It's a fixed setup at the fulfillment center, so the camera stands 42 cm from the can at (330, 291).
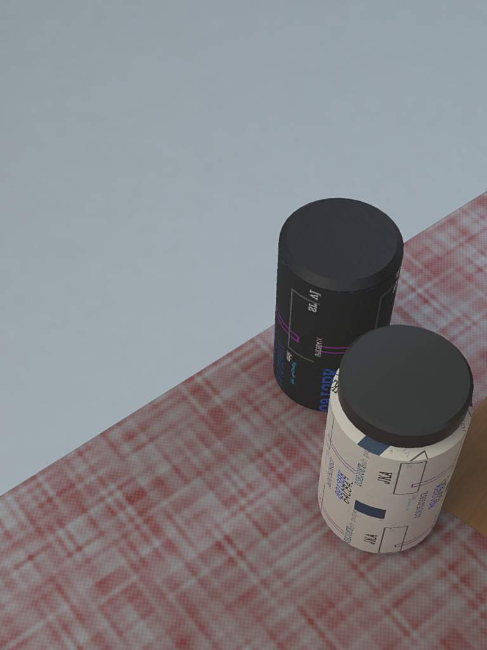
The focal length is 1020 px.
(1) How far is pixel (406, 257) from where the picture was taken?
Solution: 55.6 cm
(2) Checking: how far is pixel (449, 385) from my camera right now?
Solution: 38.3 cm
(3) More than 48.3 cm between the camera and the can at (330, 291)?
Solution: No
